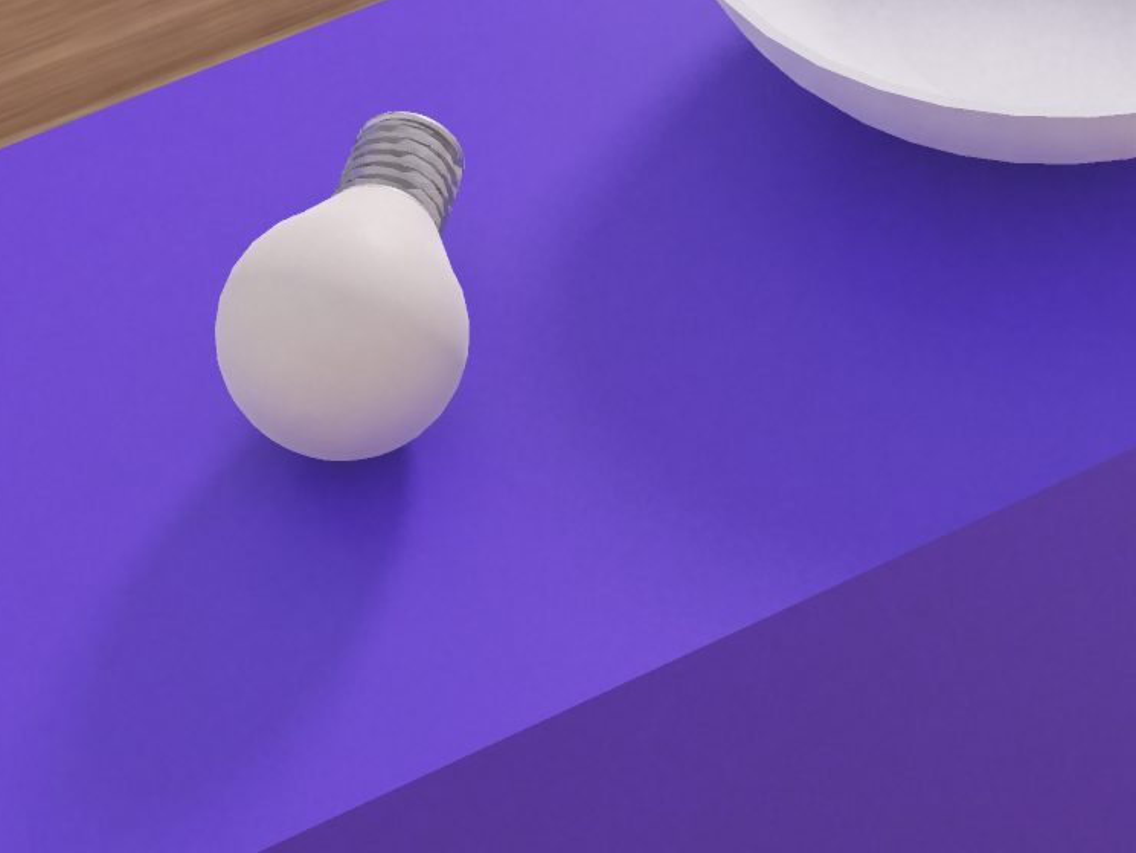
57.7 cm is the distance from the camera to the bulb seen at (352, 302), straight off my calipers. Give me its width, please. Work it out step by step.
Depth ~ 57.7 cm (as stated)
Edge pixels: (223, 290), (458, 283)
Size in pixels = sqrt((458 - 223)**2 + (290 - 283)**2) = 235 px
Focal length ~ 2880 px
Actual size = depth * size in pixels / focal length = 57.7 * 235 / 2880 = 4.7 cm
